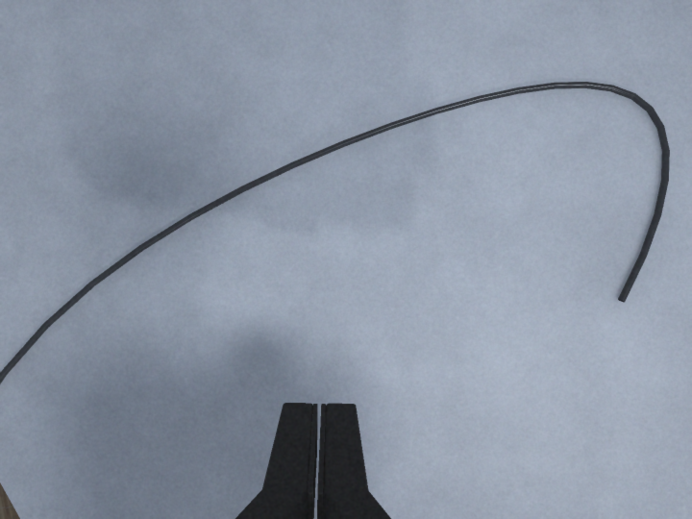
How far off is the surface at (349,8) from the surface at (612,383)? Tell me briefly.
Roughly 21.9 cm.

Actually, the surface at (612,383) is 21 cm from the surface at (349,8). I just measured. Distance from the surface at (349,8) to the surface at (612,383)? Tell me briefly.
21 cm

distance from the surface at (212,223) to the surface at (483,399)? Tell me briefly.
It comes to 14.6 cm.

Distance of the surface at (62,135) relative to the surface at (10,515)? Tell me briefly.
Straight line: 17.9 cm.

